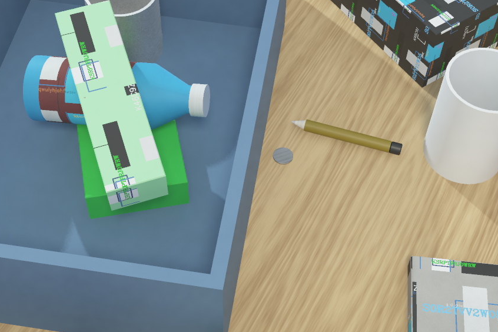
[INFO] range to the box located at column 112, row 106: 69.5 centimetres
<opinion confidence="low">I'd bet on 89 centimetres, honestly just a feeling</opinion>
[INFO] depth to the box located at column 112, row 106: 69.5 centimetres
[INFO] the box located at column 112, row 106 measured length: 18.4 centimetres
